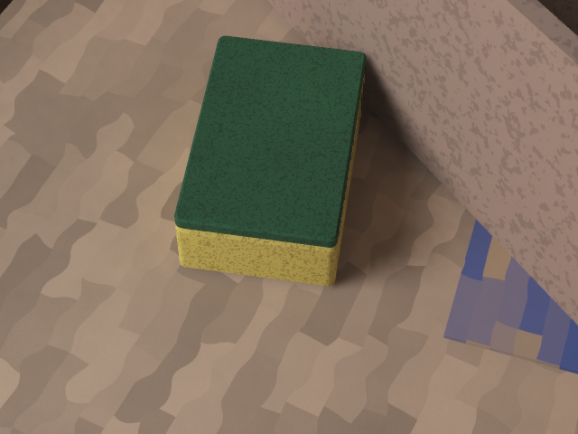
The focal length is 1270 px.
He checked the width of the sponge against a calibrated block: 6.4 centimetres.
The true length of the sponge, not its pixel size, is 10.2 centimetres.
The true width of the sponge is 6.4 centimetres.
